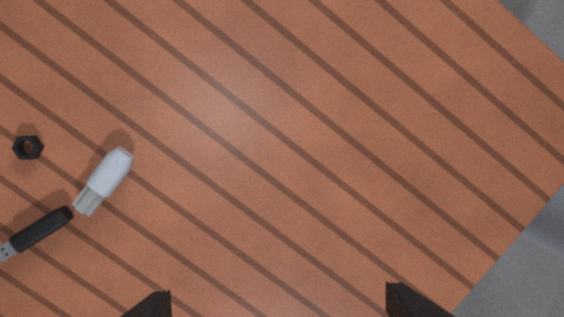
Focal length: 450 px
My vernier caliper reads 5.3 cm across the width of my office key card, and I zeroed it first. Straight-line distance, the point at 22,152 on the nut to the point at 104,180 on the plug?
About 5 cm
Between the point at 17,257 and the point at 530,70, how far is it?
About 31.8 cm
